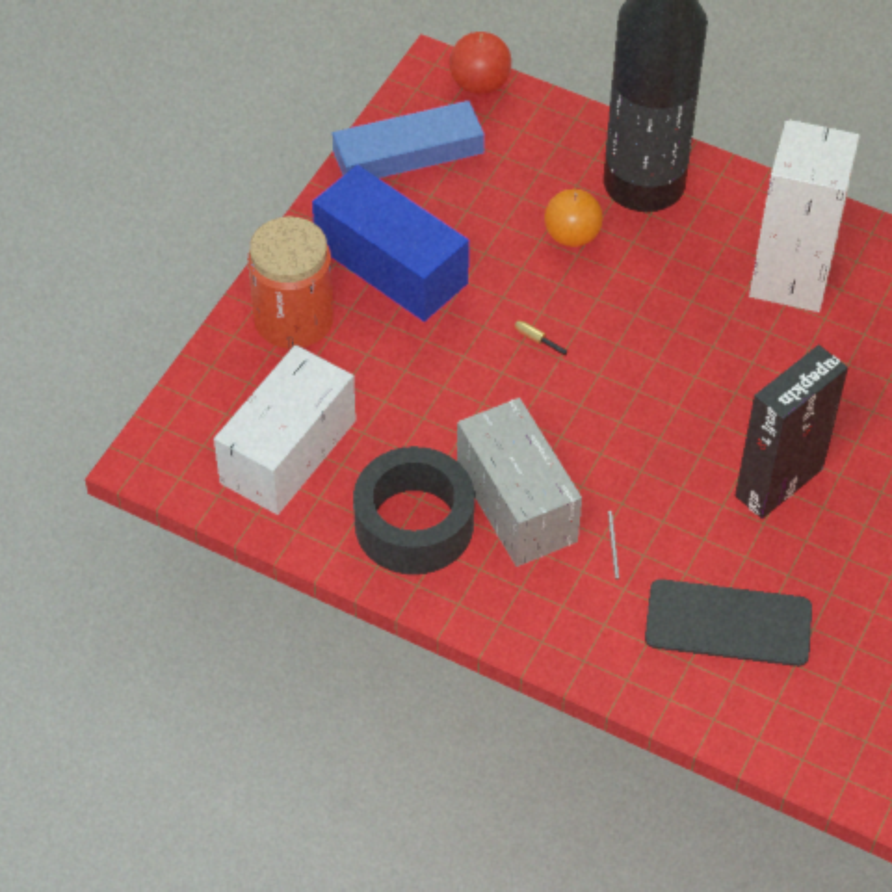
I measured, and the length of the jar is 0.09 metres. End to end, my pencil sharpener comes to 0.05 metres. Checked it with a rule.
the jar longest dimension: 0.09 metres
